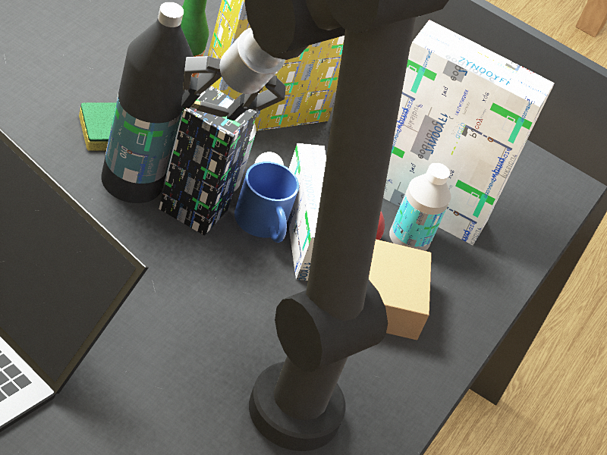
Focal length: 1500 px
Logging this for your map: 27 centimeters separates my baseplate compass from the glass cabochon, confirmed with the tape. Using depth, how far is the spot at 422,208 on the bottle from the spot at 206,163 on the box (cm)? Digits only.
31
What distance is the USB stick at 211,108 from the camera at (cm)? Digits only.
184
